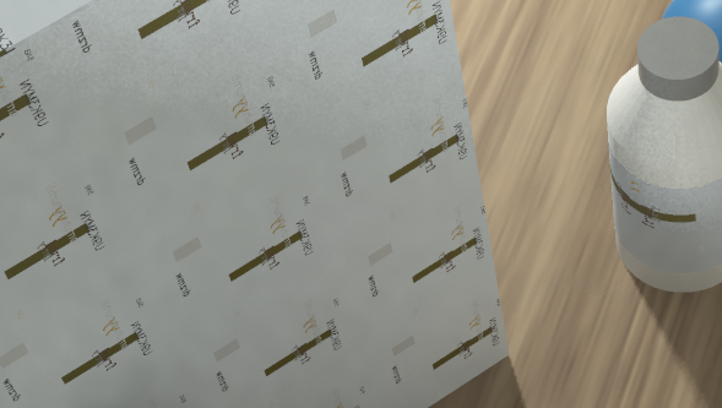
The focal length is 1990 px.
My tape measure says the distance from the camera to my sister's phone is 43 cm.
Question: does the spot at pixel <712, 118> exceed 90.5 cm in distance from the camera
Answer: no

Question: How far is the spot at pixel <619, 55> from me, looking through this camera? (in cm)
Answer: 89.5 cm.

